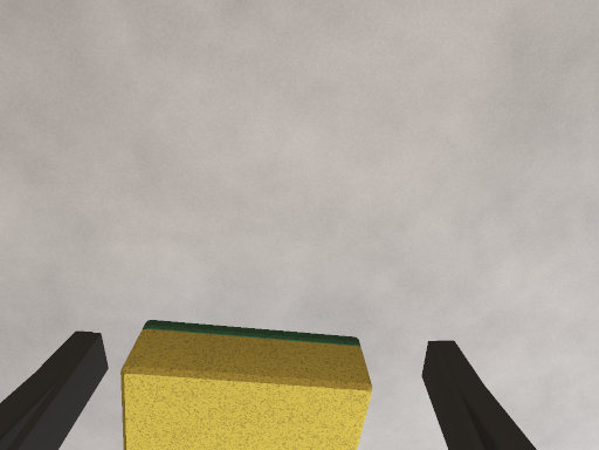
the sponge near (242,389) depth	16.2 centimetres
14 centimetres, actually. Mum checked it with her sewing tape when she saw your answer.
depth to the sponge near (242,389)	14 centimetres
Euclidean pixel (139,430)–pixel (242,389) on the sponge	4.2 centimetres
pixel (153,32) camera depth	12.3 centimetres
